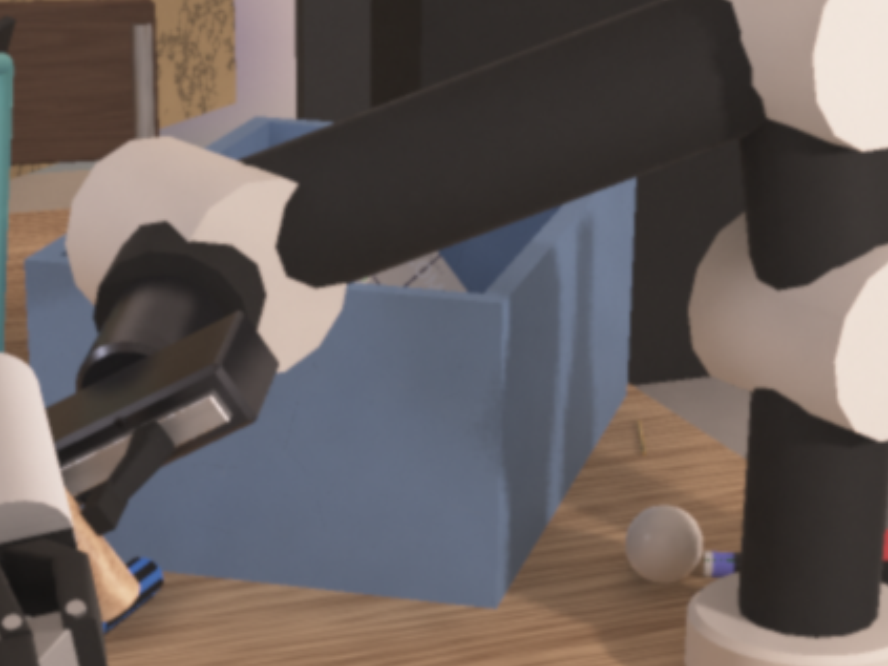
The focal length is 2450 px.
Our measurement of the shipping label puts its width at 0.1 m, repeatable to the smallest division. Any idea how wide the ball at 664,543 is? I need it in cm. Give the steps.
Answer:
Distance ≈ 133.9 cm
Opposite edges: (626, 544), (702, 544)
Span in the image = 702 - 626 = 76 px
Physical span = distance × span in the image / focal length = 133.9 × 76 / 2450 = 4.2 cm
